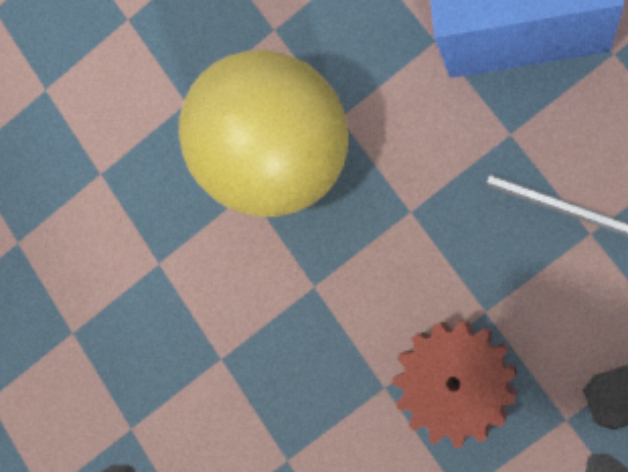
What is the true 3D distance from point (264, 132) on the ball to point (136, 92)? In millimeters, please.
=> Looks like 122 millimetres.
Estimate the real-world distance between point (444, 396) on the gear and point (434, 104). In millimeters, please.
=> They're about 127 millimetres apart.
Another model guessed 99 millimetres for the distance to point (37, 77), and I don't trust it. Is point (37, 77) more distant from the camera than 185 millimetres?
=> yes
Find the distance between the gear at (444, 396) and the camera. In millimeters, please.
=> Maybe 243 millimetres.
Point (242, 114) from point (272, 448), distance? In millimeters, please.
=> Around 148 millimetres, point to point.
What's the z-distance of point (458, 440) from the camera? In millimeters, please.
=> It's about 239 millimetres away.
